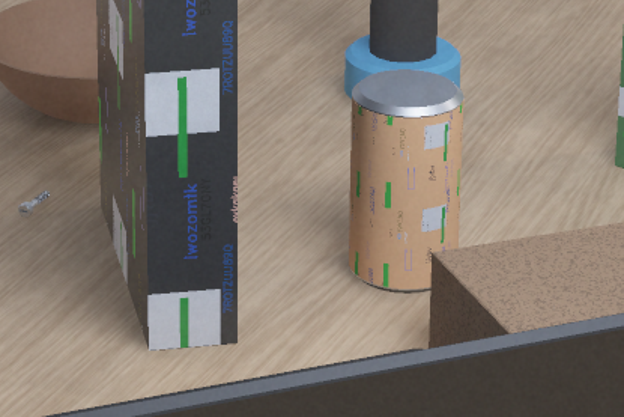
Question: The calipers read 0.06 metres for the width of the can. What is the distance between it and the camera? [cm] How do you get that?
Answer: Actual size ≈ 6.0 cm (your figure)
Opposite edges: (351, 180), (459, 182)
Size in pixels = √((459 - 351)² + (182 - 180)²) = 108 px
Focal length ≈ 2280 px
Depth = focal length × actual size / size in pixels = 2280 × 6.0 / 108 = 126.7 cm
